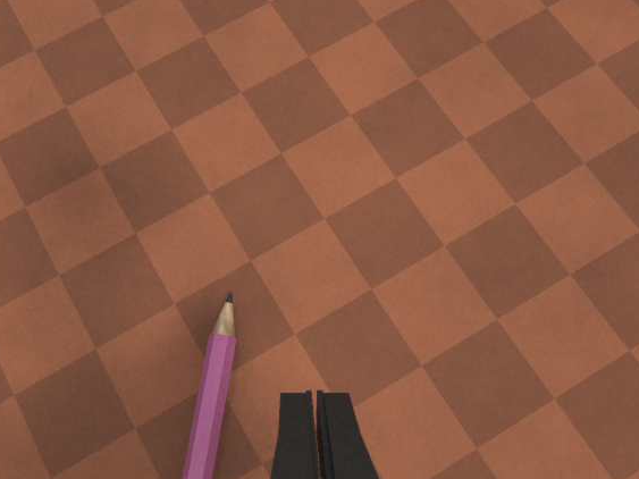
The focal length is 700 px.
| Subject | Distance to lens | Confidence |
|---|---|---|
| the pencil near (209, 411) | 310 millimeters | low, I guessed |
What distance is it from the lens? 245 millimeters.
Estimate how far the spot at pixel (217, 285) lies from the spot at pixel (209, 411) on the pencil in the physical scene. 50 millimeters.
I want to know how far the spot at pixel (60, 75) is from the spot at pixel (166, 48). 48 millimeters.
